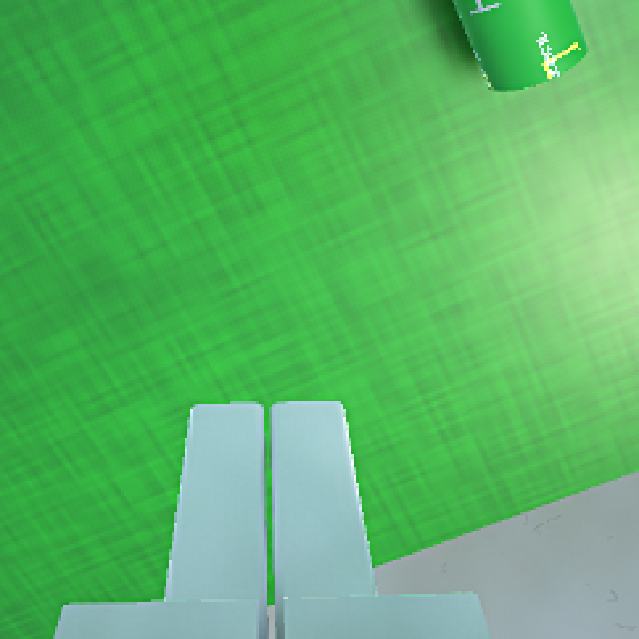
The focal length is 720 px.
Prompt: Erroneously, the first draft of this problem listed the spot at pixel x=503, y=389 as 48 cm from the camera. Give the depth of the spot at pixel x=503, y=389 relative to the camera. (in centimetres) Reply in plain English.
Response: 25.4 cm from the camera.

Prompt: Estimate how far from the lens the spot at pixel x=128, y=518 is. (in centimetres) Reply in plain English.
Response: That's 27.1 cm.

